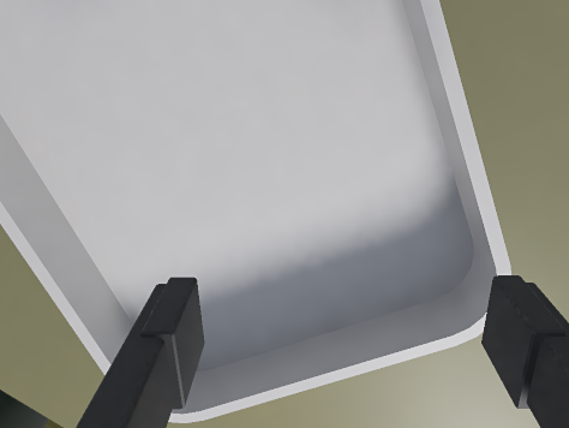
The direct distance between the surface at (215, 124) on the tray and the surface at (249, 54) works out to 3 cm.
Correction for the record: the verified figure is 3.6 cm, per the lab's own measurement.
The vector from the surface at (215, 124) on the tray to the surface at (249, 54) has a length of 3.6 cm.
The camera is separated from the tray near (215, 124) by 20.1 cm.
